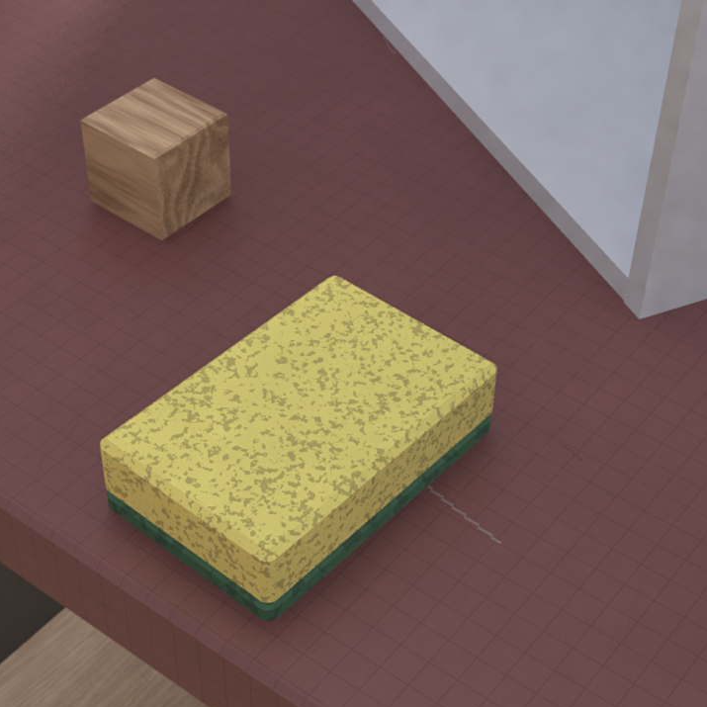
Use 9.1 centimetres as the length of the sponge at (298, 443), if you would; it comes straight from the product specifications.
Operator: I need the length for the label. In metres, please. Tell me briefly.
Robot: 0.091 m, as you mentioned.
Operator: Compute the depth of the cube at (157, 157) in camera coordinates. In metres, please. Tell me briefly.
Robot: 0.436 m from the camera.
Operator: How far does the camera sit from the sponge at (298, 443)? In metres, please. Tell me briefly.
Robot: 0.359 m.
